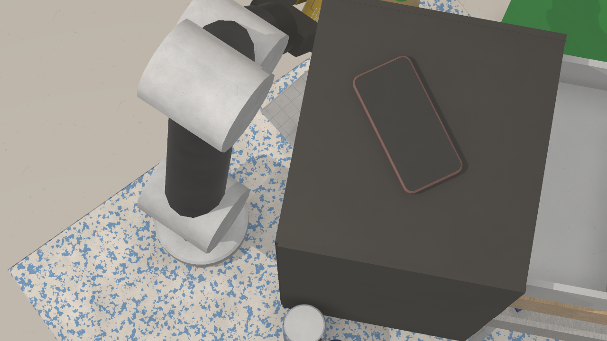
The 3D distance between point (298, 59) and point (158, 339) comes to 4 feet.
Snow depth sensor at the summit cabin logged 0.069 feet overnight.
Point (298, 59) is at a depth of 11 feet.
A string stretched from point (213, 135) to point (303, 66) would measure 2 feet.
